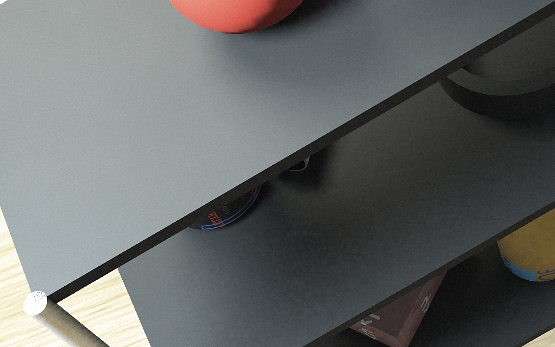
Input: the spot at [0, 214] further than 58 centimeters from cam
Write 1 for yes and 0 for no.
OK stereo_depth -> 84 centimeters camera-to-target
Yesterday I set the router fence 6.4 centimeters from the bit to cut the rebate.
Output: 1
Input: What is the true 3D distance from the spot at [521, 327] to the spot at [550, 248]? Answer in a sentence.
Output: It comes to 6 centimeters.
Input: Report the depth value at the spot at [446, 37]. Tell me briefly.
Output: Depth: 41 centimeters.
